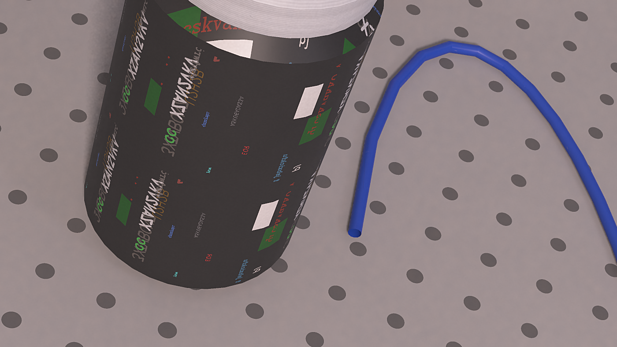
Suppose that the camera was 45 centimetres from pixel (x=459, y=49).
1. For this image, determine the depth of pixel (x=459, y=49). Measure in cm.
45 centimetres
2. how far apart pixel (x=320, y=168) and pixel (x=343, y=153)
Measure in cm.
1 centimetre
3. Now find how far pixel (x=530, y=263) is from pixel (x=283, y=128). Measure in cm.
11.5 centimetres
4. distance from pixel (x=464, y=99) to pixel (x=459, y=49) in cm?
1.9 centimetres
